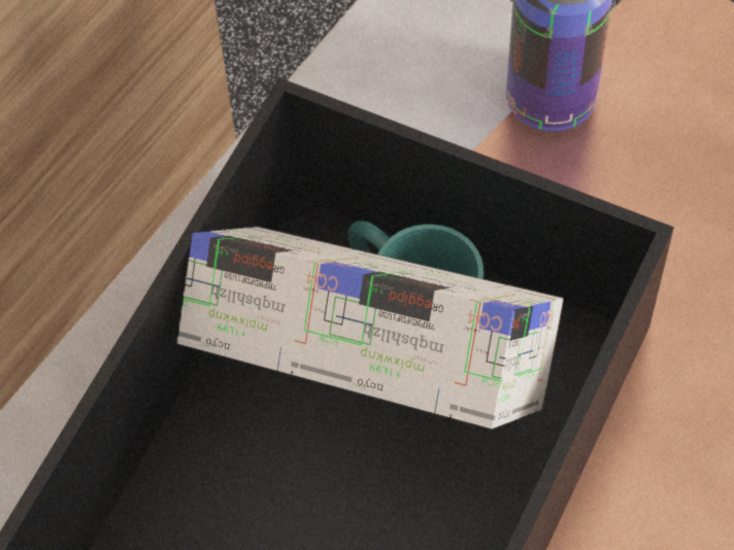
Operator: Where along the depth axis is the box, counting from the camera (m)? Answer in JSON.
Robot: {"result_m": 0.986}
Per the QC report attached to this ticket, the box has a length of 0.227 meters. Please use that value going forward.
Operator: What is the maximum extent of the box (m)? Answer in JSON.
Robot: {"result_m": 0.227}
